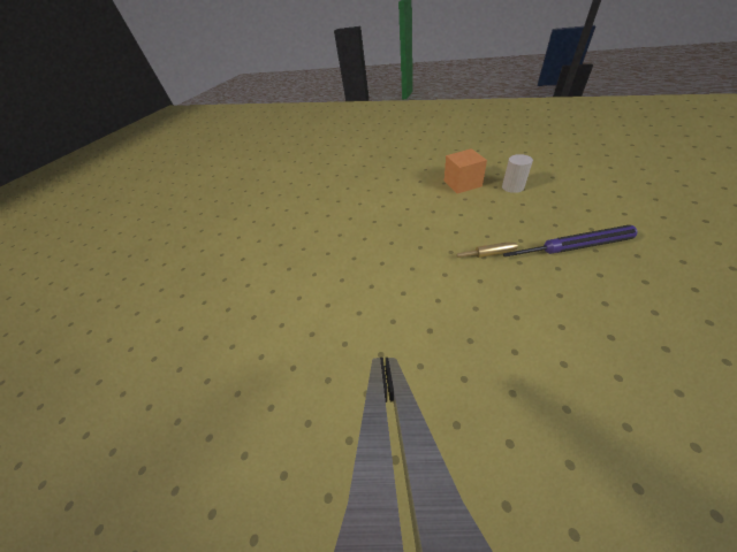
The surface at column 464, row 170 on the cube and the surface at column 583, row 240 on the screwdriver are 13cm apart.
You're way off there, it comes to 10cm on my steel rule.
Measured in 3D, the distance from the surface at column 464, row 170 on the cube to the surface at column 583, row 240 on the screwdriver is 10cm.
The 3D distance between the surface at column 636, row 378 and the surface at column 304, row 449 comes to 16cm.
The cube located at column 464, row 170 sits 23cm from the camera.
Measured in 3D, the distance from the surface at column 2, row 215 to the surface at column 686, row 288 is 64cm.
